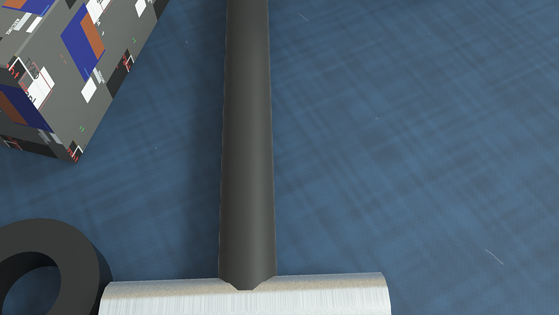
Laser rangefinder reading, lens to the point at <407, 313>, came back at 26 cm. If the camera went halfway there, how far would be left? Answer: 13 cm
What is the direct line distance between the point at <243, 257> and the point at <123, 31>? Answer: Approximately 18.8 cm
